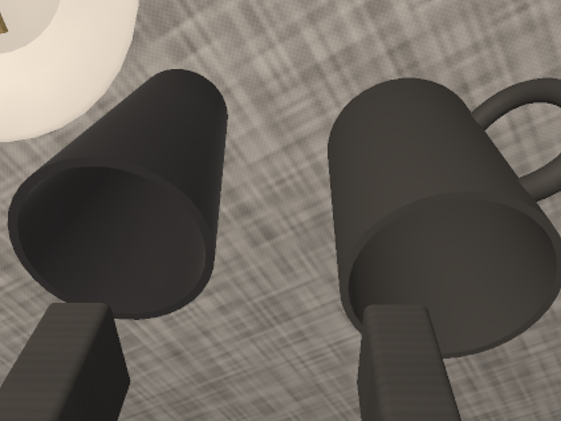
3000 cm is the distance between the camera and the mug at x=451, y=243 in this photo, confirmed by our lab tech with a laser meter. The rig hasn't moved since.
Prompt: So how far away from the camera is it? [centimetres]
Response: About 23.6 cm, going by the photo. Is 3000 cm a typo?

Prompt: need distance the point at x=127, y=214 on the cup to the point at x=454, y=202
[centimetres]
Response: 16 cm.

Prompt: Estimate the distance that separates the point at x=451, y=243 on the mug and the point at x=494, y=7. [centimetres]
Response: 10.9 cm.

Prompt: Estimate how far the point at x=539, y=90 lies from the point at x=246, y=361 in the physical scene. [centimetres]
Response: 25.6 cm.

